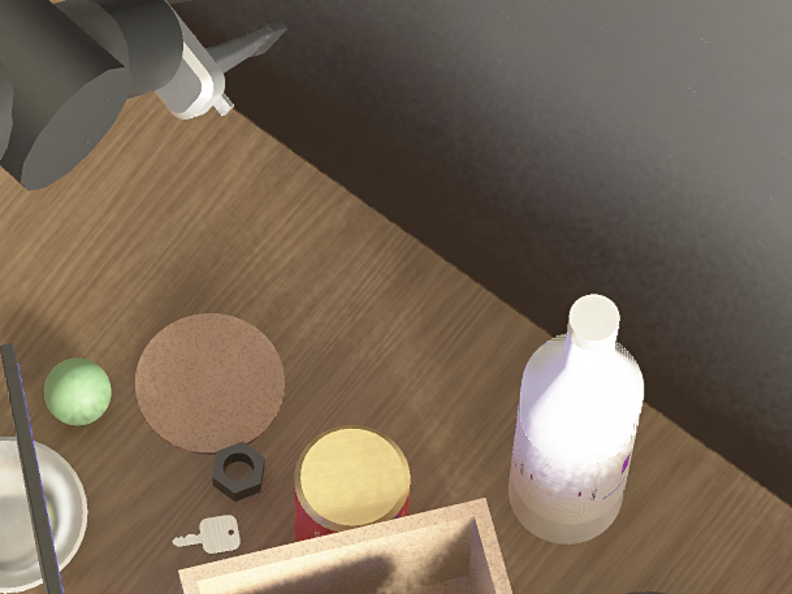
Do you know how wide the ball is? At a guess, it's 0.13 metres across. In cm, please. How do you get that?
Distance from the camera: about 281.6 cm
Edge pixels: (53, 368), (100, 415)
Apparent size = sqrt((100 - 53)^2 + (415 - 368)^2) = 66 px
Focal length: about 4260 px
Physical size = distance from the camera * apparent size / focal length = 281.6 * 66 / 4260 = 4.4 cm
